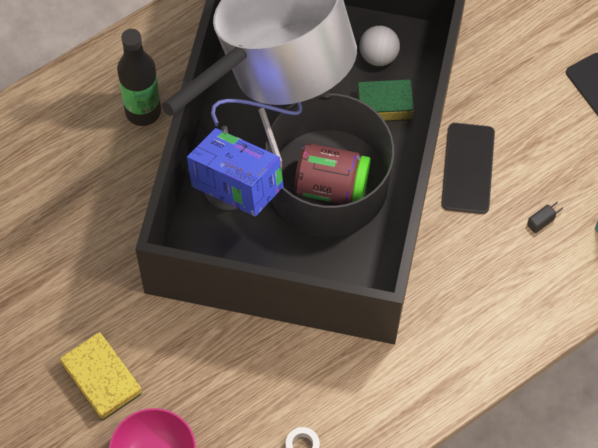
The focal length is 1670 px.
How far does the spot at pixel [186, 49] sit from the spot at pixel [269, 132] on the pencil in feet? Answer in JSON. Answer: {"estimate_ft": 1}
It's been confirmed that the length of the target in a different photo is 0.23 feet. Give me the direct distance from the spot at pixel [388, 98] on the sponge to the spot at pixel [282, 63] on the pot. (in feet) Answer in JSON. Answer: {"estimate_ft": 1}
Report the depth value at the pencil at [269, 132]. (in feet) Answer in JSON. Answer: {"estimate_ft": 8.5}
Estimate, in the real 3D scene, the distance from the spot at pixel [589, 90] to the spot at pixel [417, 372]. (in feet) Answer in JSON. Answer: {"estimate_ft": 1.9}
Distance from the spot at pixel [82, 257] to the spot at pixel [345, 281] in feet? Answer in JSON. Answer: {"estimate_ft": 1.4}
